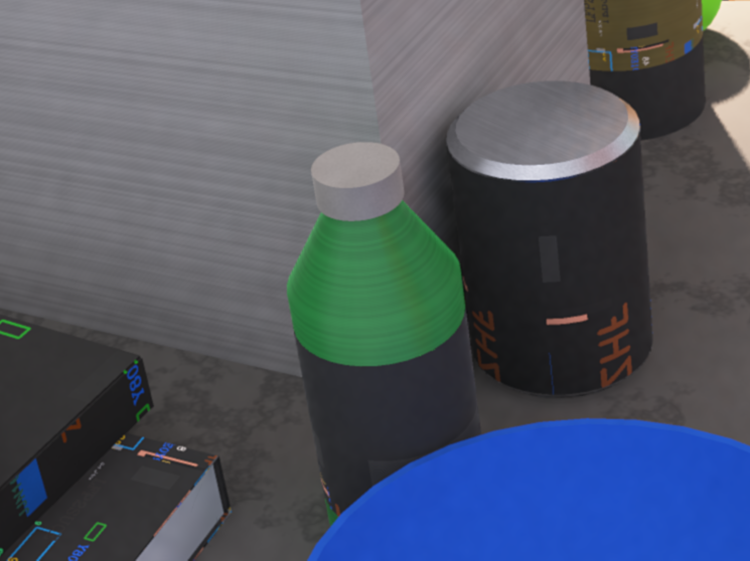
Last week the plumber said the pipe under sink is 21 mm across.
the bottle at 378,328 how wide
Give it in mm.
59 mm.
